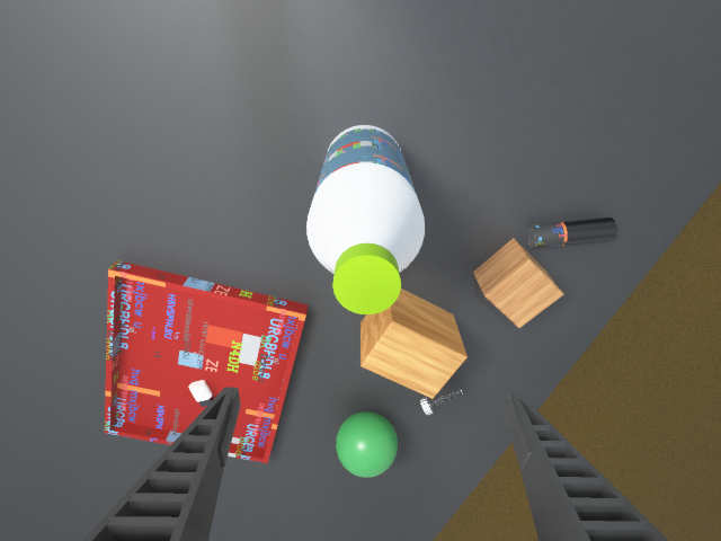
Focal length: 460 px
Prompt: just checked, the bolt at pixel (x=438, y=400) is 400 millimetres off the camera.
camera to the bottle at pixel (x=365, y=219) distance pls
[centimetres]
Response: 18 cm.

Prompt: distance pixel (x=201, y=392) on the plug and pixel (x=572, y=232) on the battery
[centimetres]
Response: 32.5 cm

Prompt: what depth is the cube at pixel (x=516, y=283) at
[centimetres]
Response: 31.3 cm.

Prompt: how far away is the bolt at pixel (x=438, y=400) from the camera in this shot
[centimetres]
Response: Depth: 40 cm.

